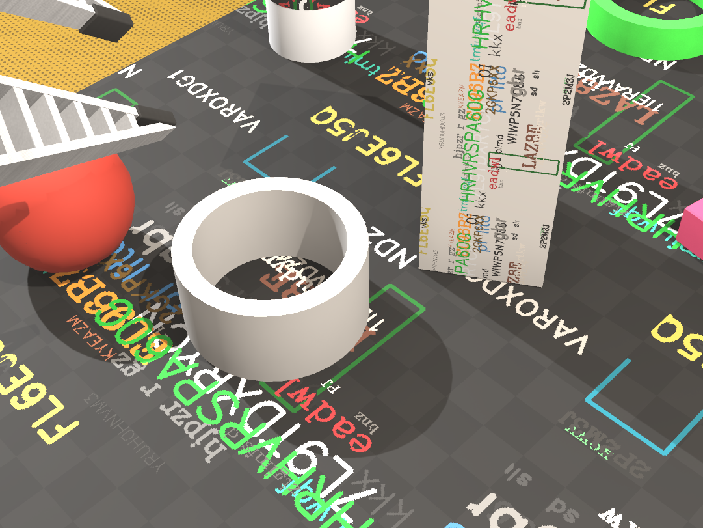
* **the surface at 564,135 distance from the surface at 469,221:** 73 mm
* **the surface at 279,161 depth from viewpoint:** 609 mm
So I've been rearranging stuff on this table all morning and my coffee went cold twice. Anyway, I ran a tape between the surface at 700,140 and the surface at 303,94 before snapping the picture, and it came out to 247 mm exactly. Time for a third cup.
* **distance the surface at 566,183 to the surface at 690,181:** 71 mm
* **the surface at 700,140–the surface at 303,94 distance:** 247 mm
